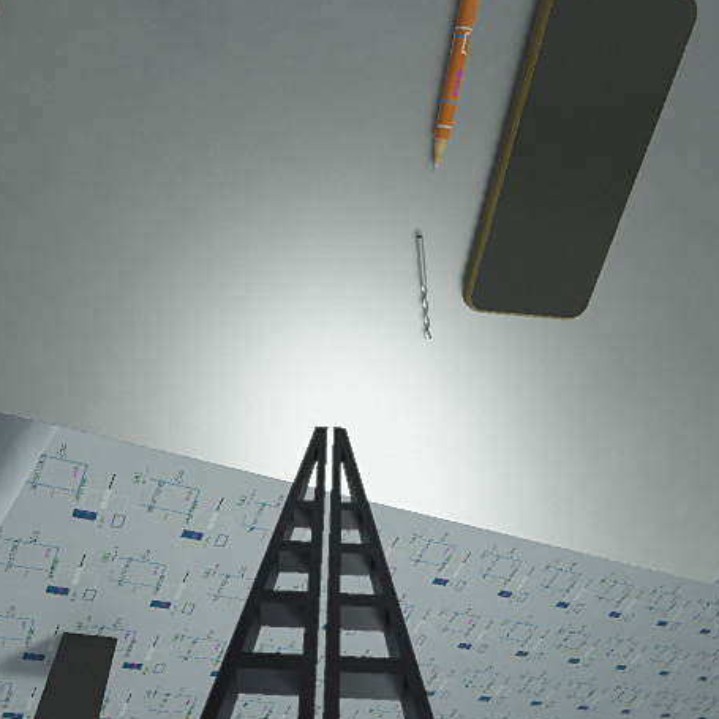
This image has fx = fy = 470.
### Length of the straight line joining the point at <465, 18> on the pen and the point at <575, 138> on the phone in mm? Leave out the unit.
77

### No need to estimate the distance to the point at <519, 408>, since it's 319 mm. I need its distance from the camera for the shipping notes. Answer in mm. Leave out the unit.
319

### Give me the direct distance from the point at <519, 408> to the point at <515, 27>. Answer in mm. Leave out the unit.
215

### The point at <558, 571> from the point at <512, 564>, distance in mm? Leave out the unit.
218

